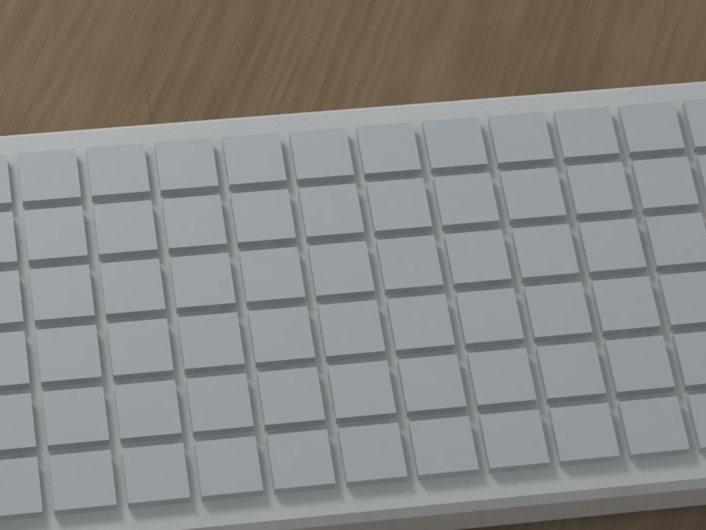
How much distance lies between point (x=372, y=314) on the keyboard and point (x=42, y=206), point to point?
96 mm.
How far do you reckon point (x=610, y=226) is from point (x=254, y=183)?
99 mm.
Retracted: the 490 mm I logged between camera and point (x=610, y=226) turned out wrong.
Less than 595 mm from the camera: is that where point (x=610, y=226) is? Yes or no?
No.
